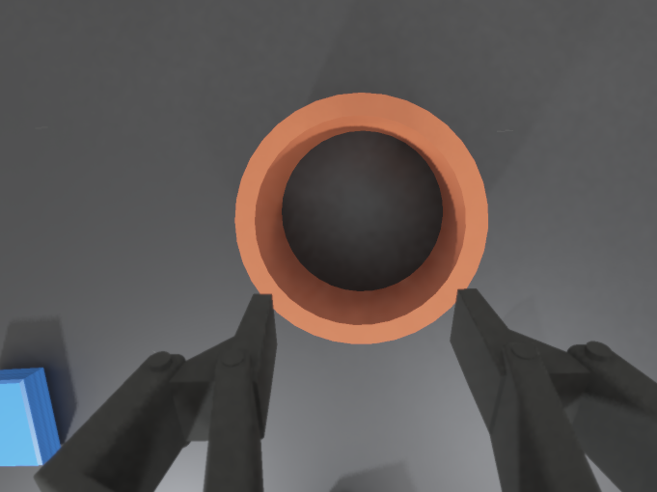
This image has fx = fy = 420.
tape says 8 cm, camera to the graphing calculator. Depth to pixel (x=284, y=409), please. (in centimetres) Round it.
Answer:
Relative to the camera, pixel (x=284, y=409) sits at a depth of 22 cm.
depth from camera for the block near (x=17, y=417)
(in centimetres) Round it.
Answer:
Along the camera's viewing axis, the block near (x=17, y=417) is 22 cm out.
